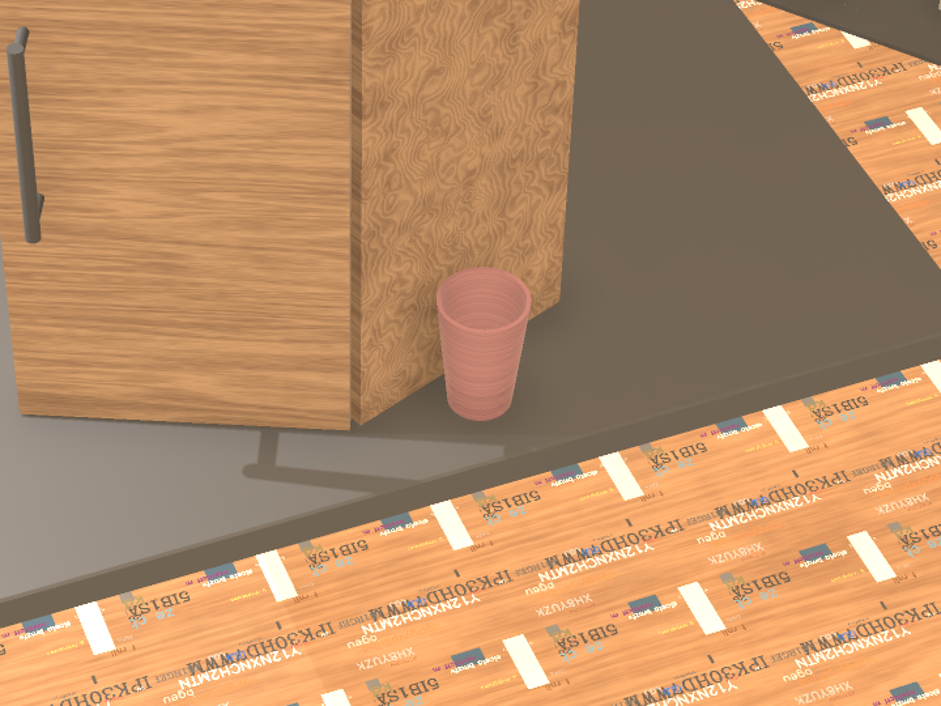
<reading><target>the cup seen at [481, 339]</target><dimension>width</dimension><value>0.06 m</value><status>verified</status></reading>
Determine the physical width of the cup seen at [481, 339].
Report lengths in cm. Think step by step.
Physical size = 6.0 cm, as given
No estimate is needed, so the answer is 6.0 cm.
